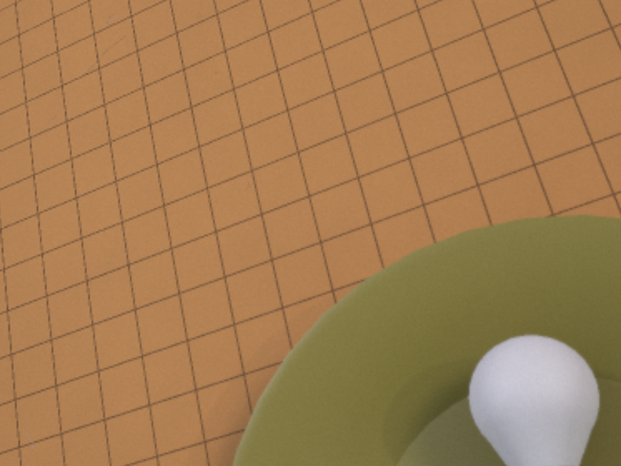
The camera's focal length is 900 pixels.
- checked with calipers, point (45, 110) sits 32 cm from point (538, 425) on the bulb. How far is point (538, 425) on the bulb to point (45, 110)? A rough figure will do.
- 32 cm
